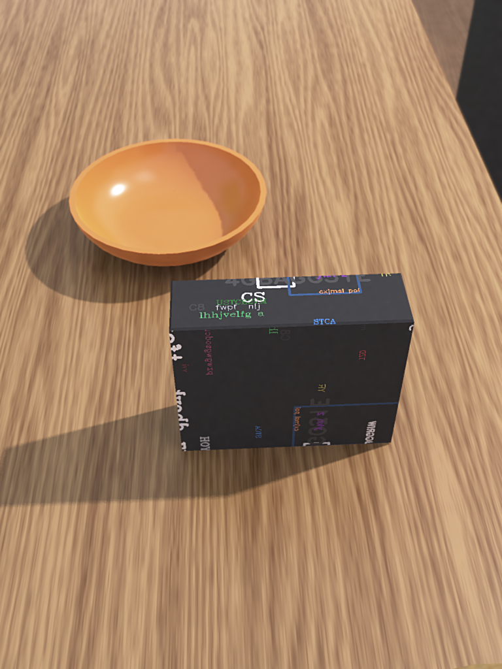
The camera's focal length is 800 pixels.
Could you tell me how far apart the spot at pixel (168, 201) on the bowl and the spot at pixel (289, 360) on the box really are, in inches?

~7.6 inches

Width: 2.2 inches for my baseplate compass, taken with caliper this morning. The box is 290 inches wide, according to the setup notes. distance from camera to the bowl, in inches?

Close to 18.3 inches.

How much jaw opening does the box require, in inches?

I think there's been a mix-up: it looks like 3.5 inches, not 290 inches.

